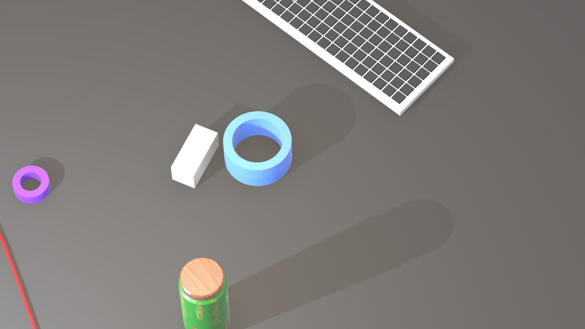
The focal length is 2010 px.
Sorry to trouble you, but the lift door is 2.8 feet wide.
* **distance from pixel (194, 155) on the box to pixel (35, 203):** 0.8 feet
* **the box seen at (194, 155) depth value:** 9.9 feet
